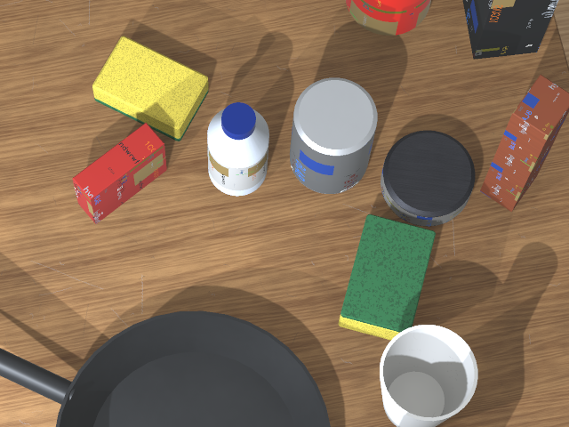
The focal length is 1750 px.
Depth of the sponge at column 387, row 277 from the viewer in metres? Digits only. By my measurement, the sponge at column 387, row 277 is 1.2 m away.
1.2
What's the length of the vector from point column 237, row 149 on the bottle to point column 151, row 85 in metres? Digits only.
0.1
